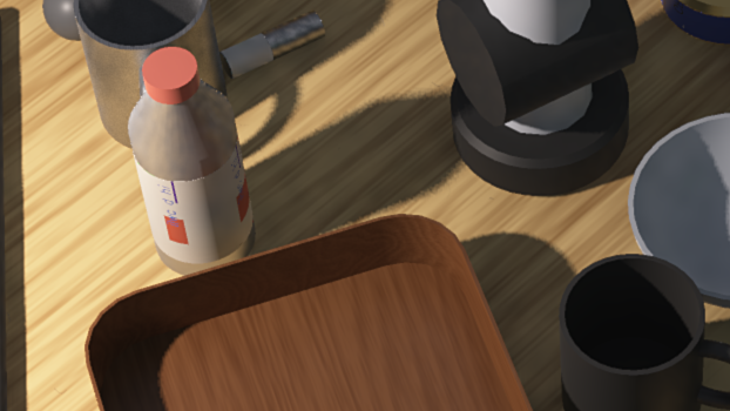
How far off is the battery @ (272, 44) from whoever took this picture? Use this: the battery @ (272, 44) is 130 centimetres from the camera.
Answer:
It's 130 centimetres away.
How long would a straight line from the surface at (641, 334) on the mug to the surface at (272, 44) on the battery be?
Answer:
24 centimetres
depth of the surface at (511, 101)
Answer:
The depth is 119 centimetres.
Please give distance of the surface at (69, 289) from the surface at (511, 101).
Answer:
22 centimetres
